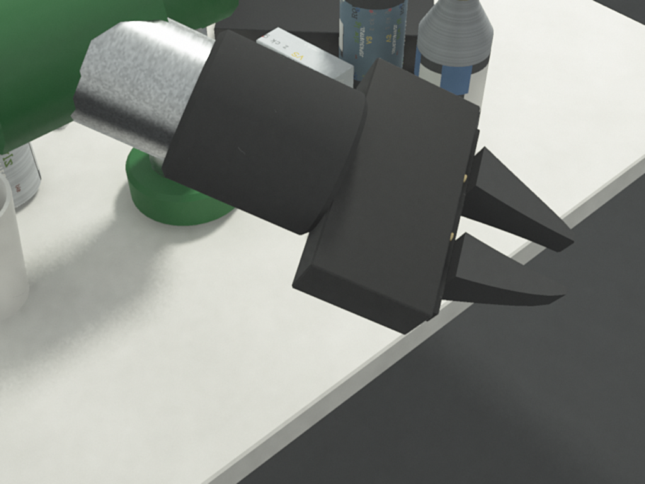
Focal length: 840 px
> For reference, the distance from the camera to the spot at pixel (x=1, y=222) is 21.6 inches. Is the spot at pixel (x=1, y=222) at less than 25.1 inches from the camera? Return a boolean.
True
